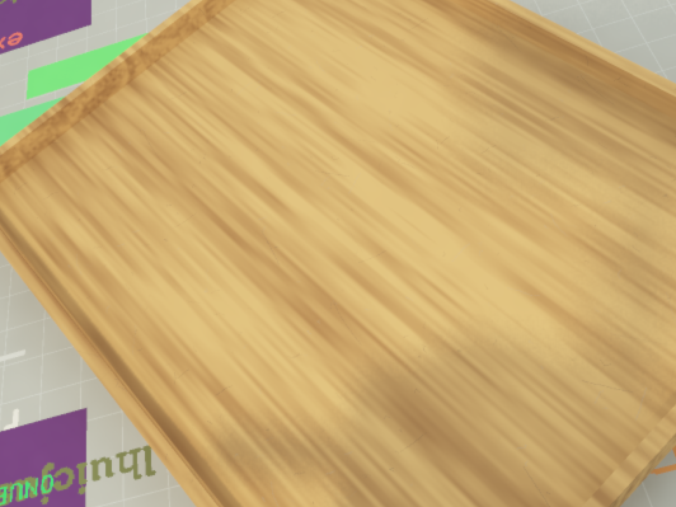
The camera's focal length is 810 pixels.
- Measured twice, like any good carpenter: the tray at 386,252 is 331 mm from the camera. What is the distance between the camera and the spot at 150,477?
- roughly 308 mm
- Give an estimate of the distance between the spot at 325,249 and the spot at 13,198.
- roughly 168 mm
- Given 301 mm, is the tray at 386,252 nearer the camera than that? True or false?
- false
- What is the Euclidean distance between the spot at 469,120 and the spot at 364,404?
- roughly 137 mm
